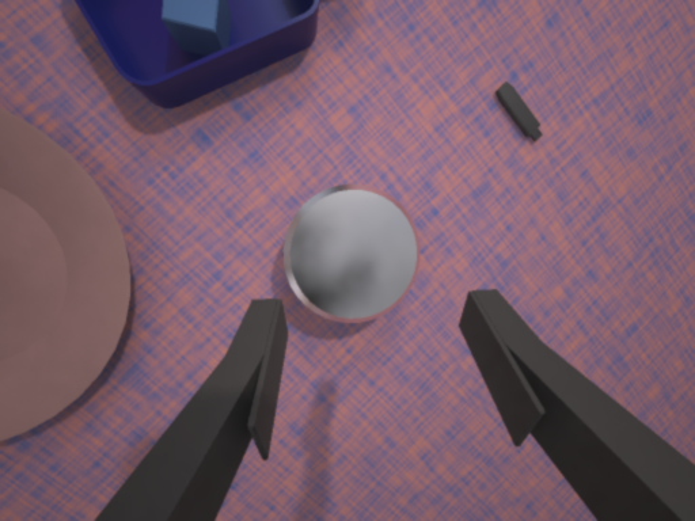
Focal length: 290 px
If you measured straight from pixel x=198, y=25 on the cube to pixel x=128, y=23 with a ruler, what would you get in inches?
approx. 2.2 inches
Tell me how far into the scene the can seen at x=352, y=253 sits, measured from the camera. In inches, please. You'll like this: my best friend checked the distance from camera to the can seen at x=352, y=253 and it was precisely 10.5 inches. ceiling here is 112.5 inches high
10.5 inches
